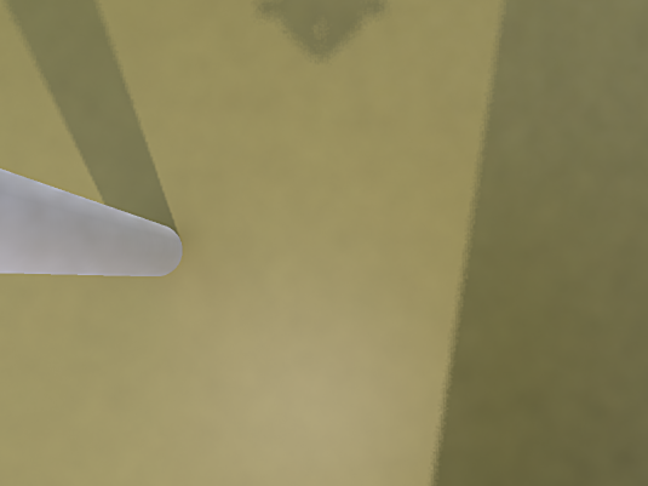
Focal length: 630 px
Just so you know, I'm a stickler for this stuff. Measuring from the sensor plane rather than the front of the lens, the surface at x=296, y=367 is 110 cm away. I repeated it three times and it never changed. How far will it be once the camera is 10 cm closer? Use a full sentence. That would be 100 cm.
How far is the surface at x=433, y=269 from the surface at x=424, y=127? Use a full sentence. The direct distance between the surface at x=433, y=269 and the surface at x=424, y=127 works out to 25 cm.
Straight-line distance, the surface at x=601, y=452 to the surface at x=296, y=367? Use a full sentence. The surface at x=601, y=452 and the surface at x=296, y=367 are 54.7 cm apart.
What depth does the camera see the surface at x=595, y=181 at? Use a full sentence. The distance between the lens and the surface at x=595, y=181 is 112.1 cm.
